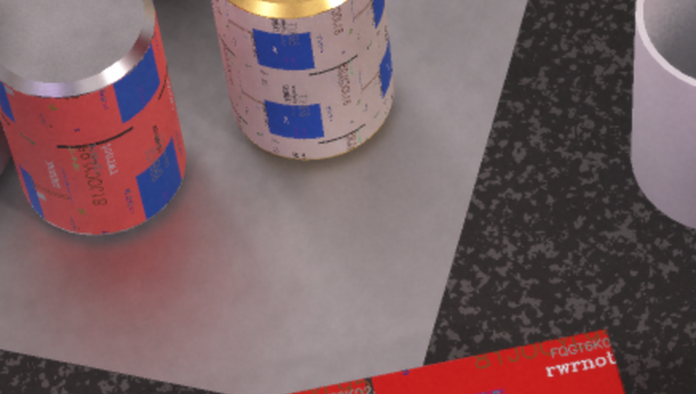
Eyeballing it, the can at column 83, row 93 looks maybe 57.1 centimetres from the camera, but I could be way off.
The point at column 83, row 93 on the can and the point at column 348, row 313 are 15.2 centimetres apart.
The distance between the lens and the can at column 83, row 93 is 103.9 centimetres.
